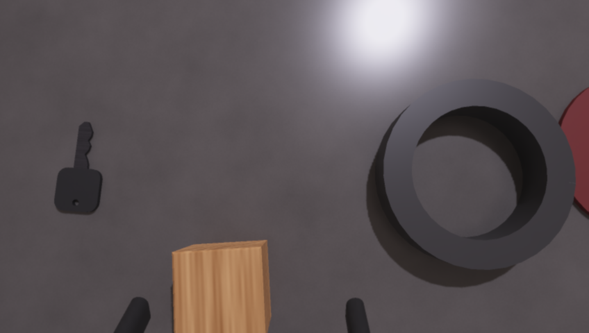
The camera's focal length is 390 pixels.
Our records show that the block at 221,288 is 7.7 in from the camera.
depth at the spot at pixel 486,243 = 8.6 in.
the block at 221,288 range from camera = 7.7 in.
